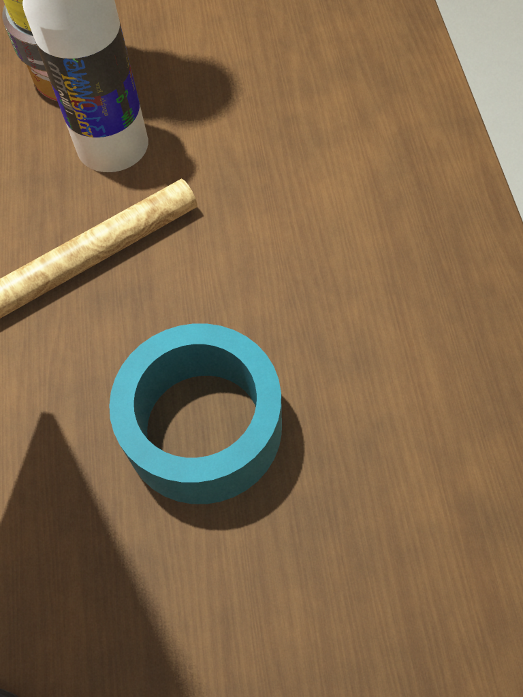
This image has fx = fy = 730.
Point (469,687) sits 41.5 cm from the camera.
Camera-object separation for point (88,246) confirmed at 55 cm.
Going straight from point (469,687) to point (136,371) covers 27.7 cm.
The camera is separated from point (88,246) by 55 cm.
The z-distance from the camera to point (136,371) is 47.3 cm.
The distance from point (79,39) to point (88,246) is 14.4 cm.
